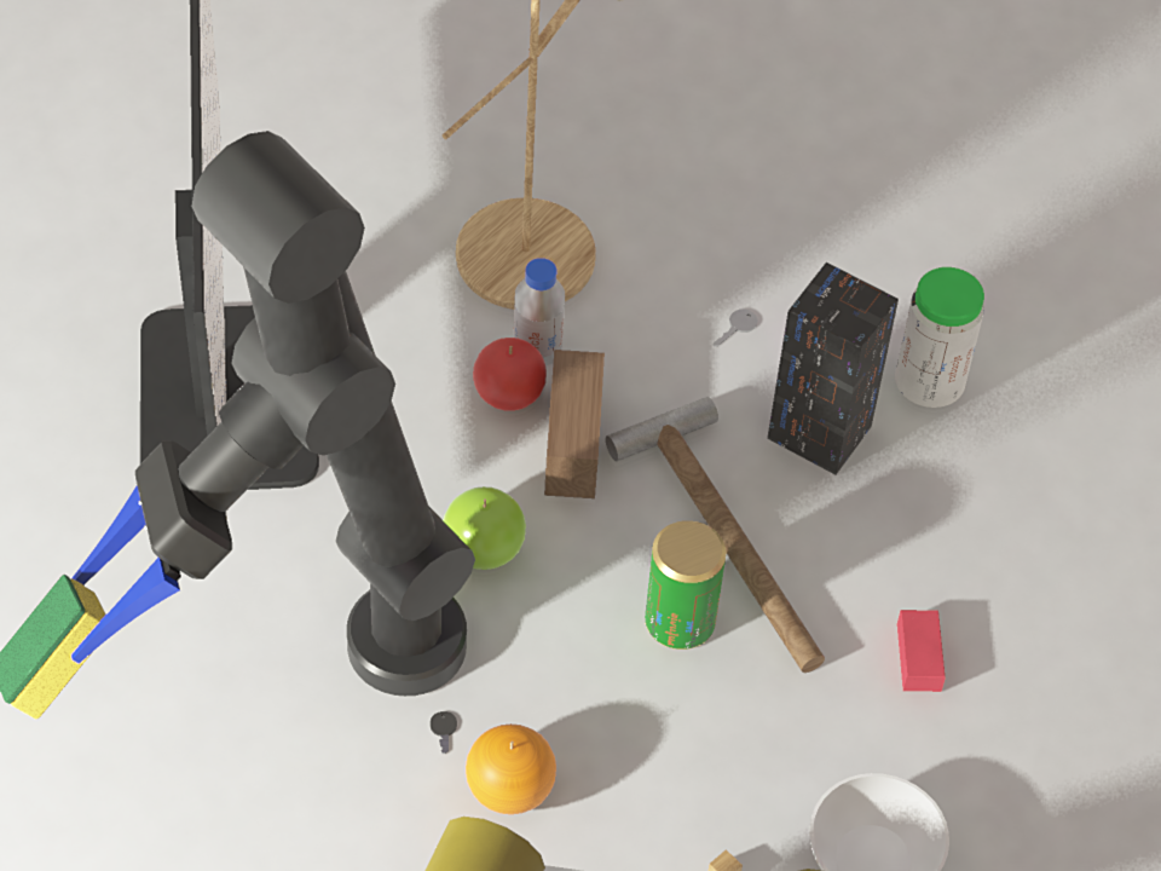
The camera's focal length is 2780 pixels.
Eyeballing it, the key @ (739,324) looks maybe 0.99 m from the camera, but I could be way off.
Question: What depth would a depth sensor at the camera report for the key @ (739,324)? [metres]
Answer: Approx. 2.78 m.

